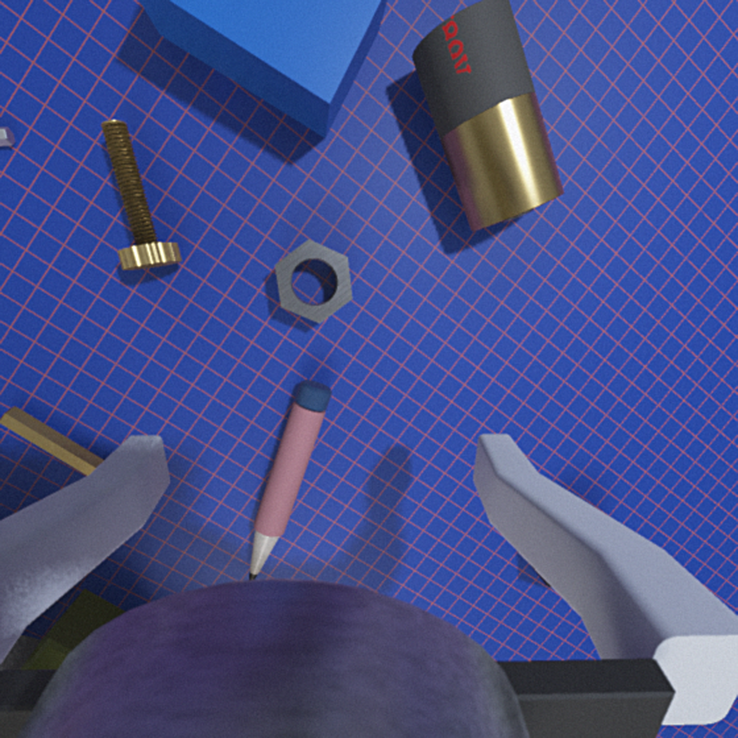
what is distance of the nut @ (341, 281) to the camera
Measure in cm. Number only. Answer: 16
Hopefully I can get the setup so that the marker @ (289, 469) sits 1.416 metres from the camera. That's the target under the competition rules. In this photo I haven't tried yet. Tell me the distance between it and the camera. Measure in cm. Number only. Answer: 17.2
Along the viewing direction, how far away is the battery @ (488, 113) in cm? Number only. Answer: 13.8
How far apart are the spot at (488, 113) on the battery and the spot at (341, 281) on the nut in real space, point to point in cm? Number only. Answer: 7
